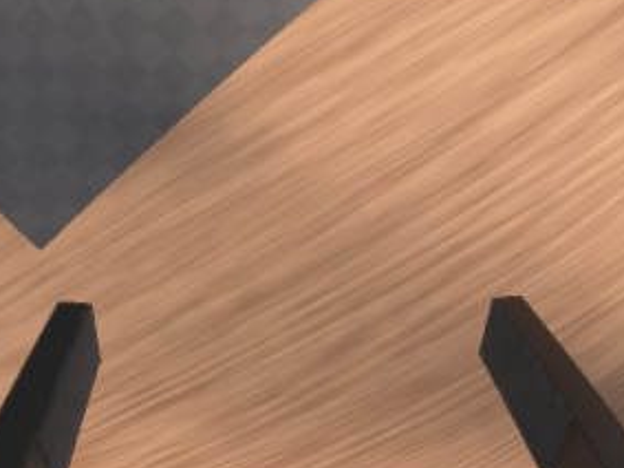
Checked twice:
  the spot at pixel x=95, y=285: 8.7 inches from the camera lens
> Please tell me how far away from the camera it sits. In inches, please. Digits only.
8.7
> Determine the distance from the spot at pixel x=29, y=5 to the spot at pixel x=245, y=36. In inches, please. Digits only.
2.9
